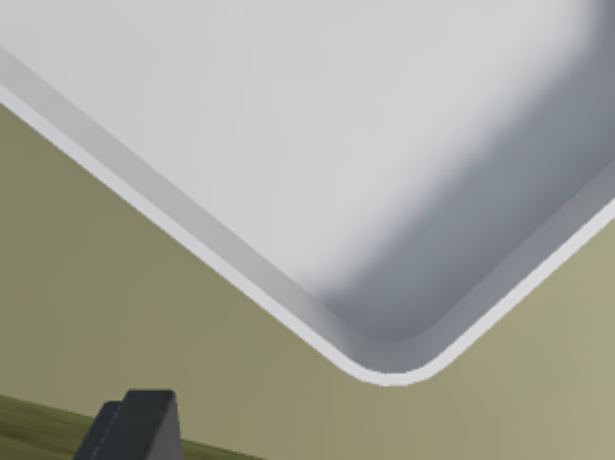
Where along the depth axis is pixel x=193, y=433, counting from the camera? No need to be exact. 34 centimeters
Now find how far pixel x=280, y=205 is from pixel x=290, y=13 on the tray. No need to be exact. 7 centimeters
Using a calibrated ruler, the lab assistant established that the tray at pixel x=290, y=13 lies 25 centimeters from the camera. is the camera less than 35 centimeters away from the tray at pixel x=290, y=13 yes
